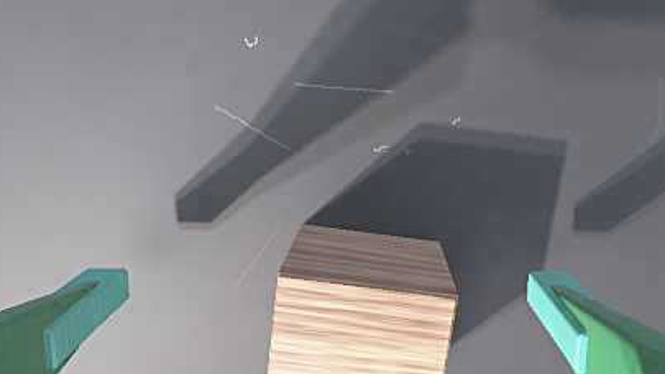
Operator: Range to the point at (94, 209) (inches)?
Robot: 6.5 inches.
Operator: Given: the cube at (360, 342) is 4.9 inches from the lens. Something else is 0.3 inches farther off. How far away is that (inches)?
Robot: 5.2 inches.
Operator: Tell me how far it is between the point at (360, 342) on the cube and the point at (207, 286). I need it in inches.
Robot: 2.4 inches.
